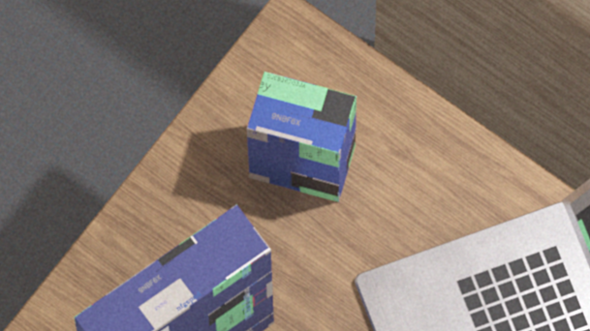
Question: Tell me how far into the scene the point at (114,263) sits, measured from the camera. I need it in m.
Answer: 4.37 m

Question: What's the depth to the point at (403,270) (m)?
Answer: 4.36 m

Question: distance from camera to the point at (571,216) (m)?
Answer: 4.37 m

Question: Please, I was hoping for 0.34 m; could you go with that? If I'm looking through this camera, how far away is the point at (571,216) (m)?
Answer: 4.37 m

